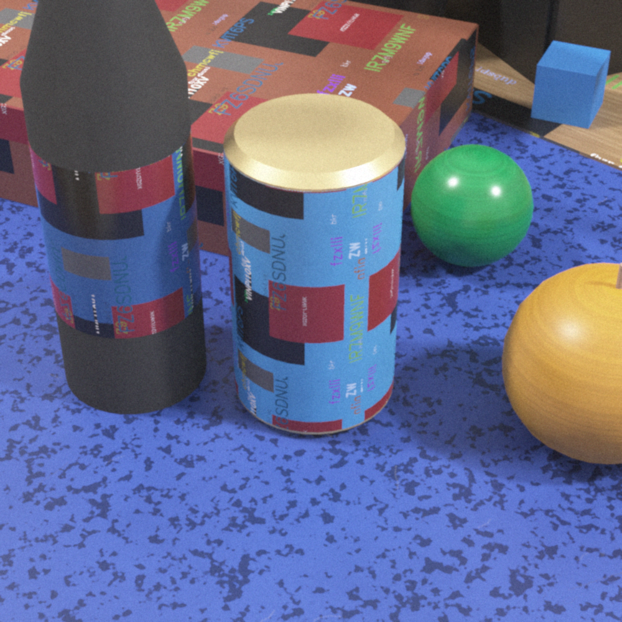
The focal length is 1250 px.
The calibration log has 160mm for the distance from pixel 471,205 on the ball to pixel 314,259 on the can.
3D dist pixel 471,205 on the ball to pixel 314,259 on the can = 160mm
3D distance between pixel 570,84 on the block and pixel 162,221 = 368mm
